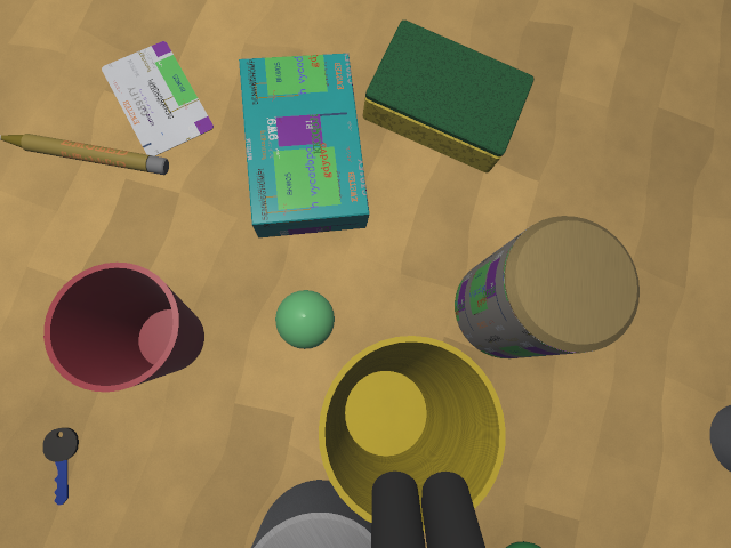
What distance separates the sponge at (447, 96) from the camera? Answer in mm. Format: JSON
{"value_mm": 350}
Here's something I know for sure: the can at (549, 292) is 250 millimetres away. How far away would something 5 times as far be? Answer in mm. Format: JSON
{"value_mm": 1250}
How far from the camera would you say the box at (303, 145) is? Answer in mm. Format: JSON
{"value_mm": 339}
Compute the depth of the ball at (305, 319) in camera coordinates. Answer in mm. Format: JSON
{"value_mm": 308}
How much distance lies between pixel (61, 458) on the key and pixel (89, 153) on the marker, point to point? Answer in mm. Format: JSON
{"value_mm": 212}
